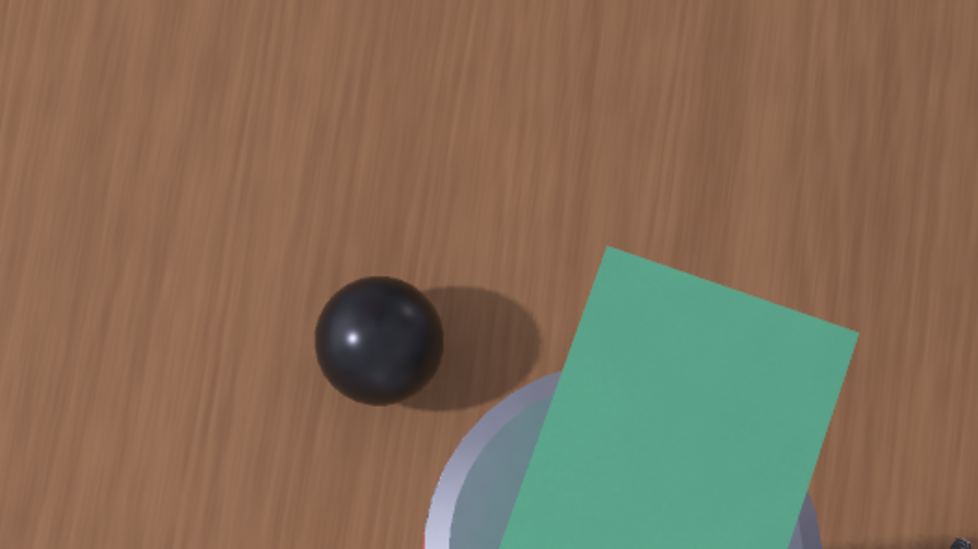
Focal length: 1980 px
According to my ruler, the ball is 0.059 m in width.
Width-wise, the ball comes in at 0.059 m.
